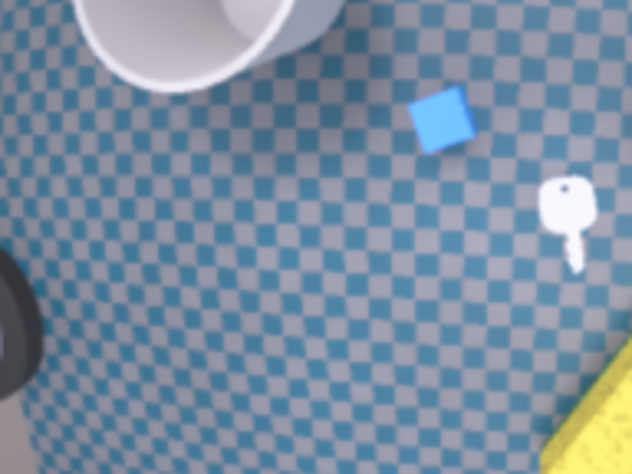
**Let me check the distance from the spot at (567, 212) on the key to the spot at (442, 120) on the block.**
6.5 cm

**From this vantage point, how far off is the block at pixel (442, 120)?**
27.6 cm

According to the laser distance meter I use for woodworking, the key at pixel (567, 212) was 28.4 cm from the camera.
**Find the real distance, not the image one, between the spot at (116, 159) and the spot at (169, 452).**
15.3 cm

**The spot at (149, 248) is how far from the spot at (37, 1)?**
13.7 cm

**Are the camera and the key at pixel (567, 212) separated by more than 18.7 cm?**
yep

